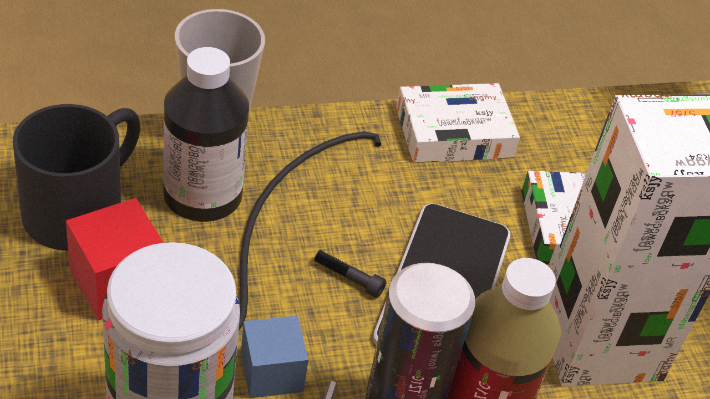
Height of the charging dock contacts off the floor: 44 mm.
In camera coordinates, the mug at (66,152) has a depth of 919 mm.
